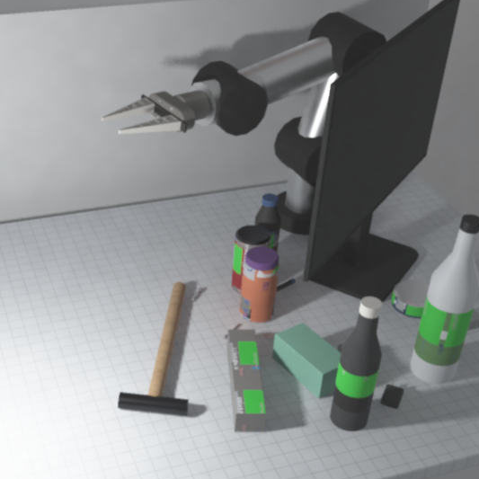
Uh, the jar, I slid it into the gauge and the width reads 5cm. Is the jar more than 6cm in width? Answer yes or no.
no

